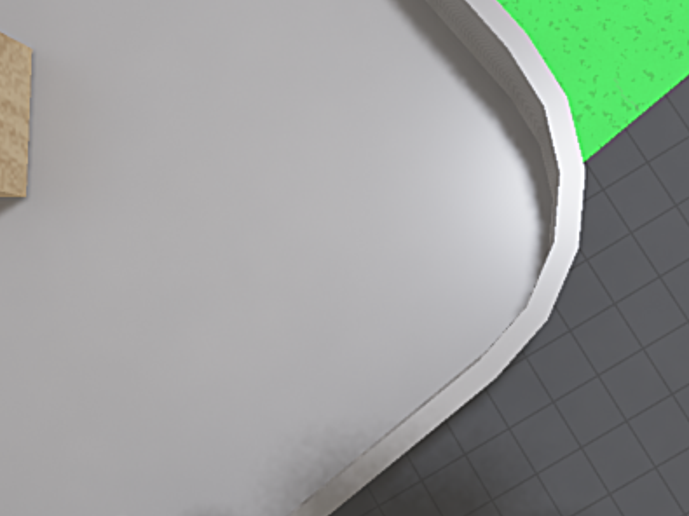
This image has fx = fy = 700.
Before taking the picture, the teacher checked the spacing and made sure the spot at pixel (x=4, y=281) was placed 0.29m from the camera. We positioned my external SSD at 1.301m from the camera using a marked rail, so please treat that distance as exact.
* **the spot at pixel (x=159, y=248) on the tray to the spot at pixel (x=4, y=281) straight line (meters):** 0.063
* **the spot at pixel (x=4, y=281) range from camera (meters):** 0.29
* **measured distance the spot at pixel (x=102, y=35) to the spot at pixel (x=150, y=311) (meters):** 0.108
